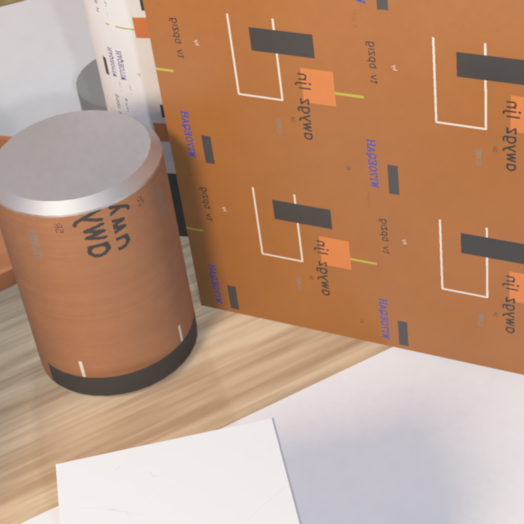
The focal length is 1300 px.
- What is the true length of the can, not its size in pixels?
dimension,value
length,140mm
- 140mm
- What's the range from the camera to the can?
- 584mm
